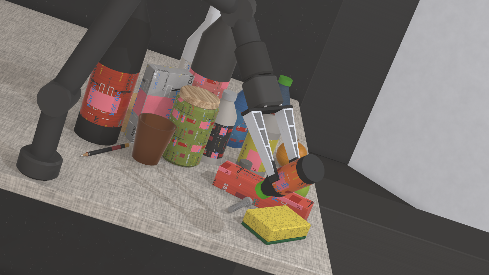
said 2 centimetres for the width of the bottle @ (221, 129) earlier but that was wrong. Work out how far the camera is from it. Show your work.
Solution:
Physical span ≈ 4.2 cm
Edge pixels: (213, 125), (232, 131)
Apparent span = √((232 - 213)² + (131 - 125)²) = 20 px
Focal length ≈ 840 px
Distance from the camera = focal length × physical span / apparent span = 840 × 4.2 / 20 = 176.4 cm
